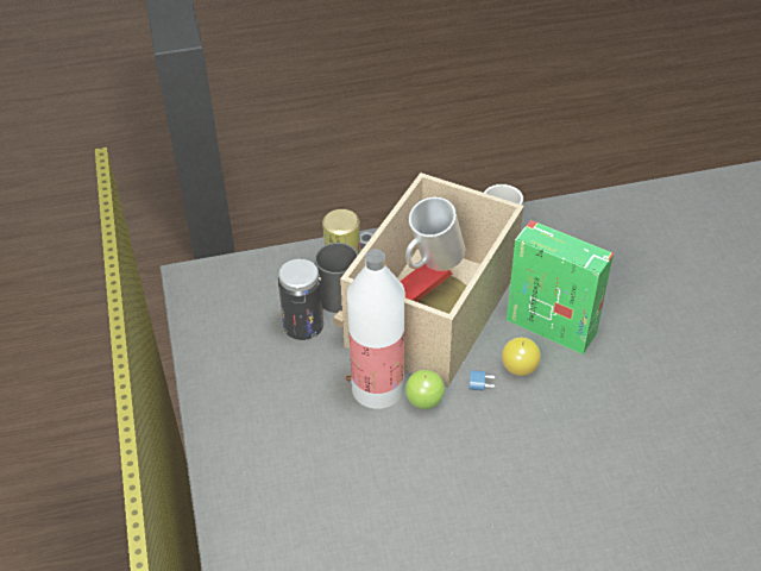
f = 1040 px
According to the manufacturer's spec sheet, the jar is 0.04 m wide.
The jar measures 0.04 m across.
